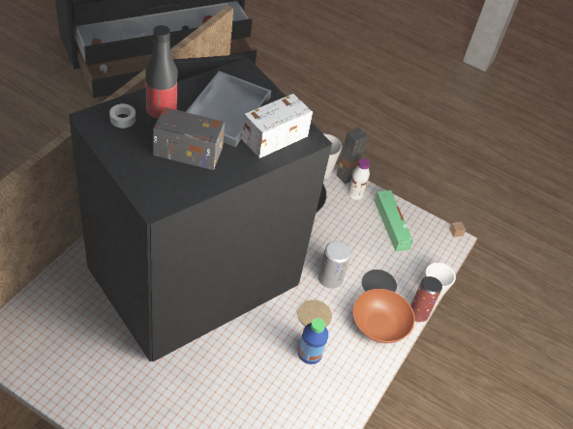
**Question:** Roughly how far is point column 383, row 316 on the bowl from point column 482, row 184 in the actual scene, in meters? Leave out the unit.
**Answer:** 1.46

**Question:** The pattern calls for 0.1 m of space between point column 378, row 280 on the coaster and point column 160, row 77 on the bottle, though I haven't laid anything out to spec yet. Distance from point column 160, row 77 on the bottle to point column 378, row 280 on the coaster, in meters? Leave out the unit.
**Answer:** 0.86

